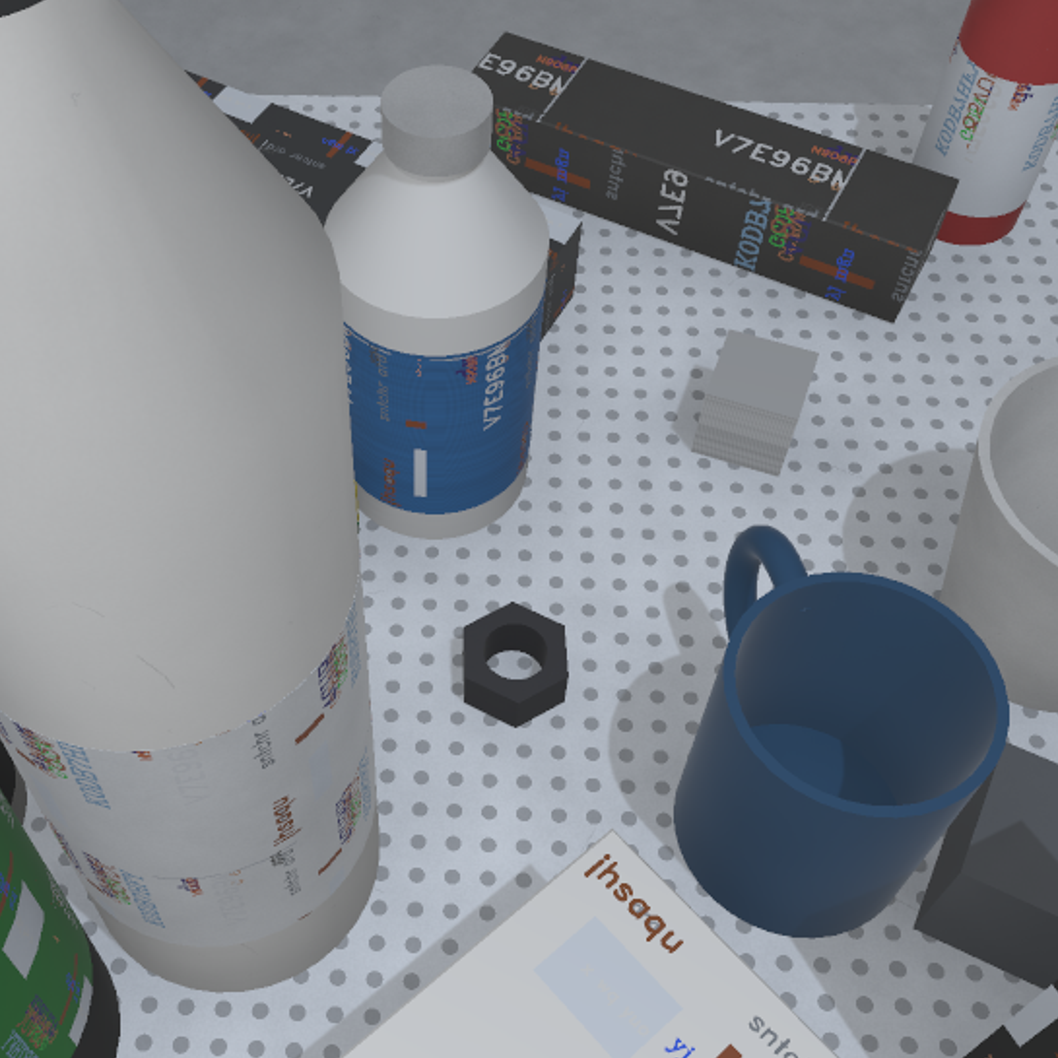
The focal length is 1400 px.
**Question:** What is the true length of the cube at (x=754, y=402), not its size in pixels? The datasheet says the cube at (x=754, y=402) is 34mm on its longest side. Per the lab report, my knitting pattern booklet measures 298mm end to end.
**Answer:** It's 34mm long.

